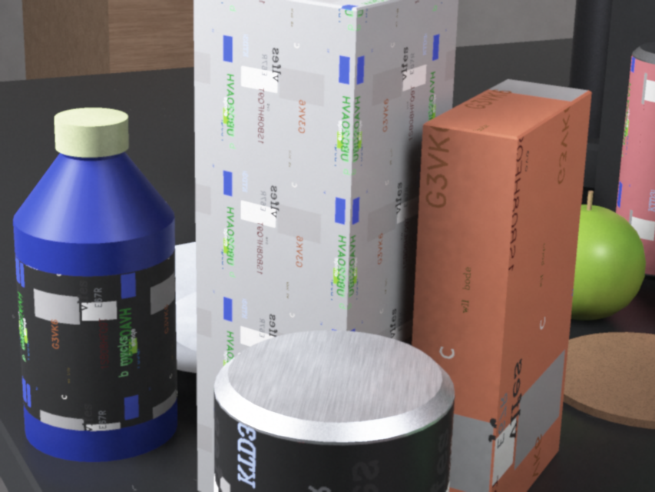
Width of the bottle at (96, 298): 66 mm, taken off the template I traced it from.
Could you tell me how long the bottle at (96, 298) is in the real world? 151 mm
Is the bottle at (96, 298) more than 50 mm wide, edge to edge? yes
